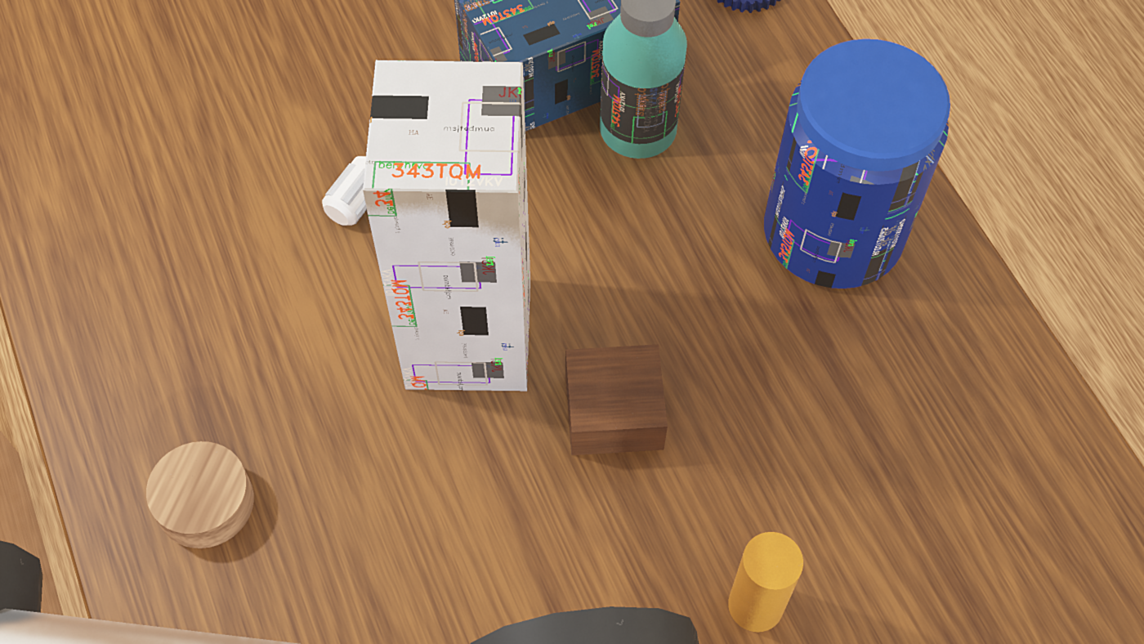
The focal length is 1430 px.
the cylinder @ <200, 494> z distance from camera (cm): 74.7
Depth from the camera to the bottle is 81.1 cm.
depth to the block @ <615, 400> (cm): 76.6
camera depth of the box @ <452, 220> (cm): 64.8
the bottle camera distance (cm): 81.1
